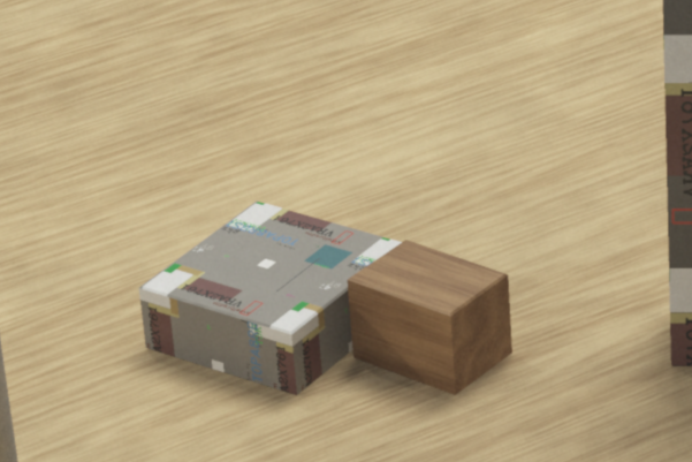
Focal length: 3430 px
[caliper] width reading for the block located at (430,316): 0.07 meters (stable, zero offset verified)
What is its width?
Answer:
0.07 meters
